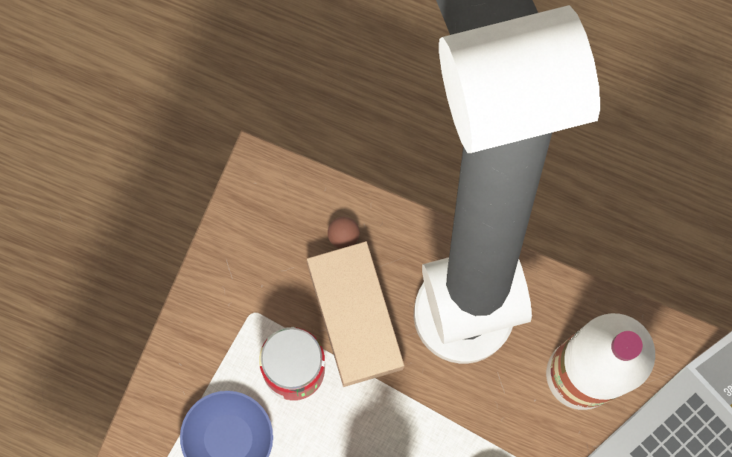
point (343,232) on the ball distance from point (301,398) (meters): 0.2
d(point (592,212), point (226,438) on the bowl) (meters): 1.1
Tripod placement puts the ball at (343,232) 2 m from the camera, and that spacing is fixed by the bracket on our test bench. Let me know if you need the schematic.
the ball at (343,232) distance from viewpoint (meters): 2
